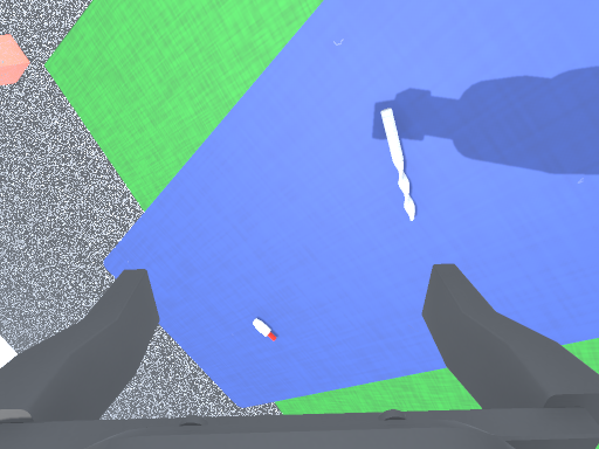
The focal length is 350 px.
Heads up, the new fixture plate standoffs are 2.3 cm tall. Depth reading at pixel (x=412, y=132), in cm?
about 22.6cm
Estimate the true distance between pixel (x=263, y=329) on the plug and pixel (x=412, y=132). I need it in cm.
about 26cm
